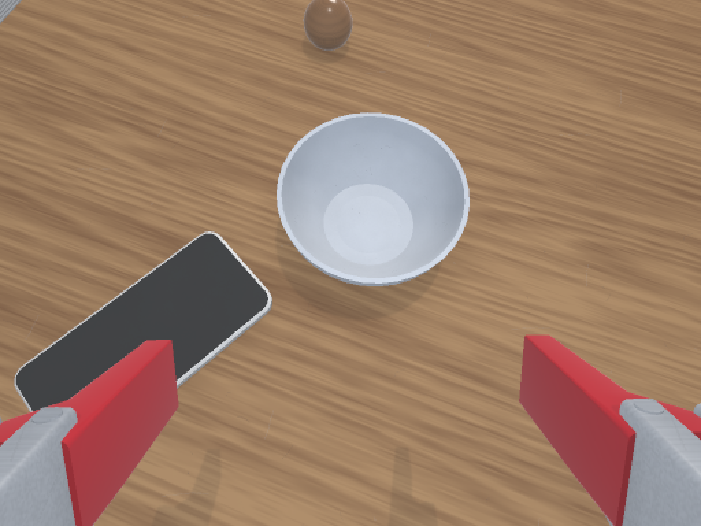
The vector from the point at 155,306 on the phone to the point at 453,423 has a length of 202 mm.
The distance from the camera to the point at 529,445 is 258 mm.
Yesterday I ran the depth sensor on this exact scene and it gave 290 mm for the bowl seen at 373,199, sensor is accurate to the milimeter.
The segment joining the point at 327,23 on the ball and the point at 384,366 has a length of 244 mm.
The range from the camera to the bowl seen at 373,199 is 290 mm.
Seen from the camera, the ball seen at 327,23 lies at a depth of 309 mm.
